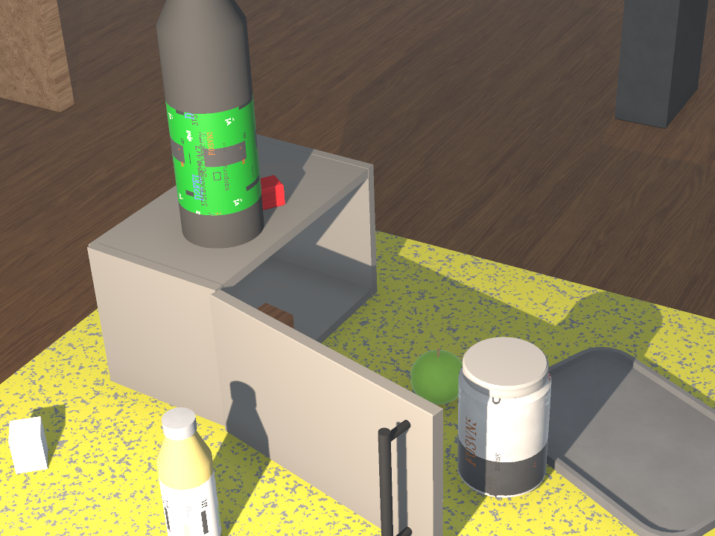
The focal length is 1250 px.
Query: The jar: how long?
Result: 15.7 cm
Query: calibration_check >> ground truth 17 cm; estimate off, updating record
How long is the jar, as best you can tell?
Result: 17 cm
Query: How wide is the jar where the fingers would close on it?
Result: 9.3 cm
